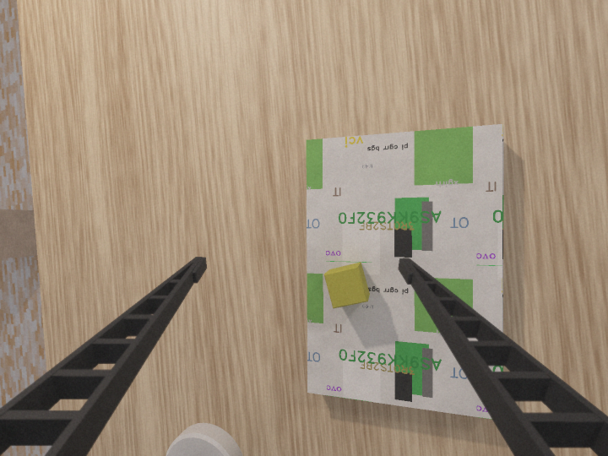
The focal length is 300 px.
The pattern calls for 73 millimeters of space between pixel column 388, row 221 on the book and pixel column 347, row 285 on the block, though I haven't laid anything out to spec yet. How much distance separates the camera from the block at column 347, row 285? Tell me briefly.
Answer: Somewhere near 244 millimeters.
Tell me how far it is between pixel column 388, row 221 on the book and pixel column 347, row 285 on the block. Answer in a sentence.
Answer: I get 67 millimeters.
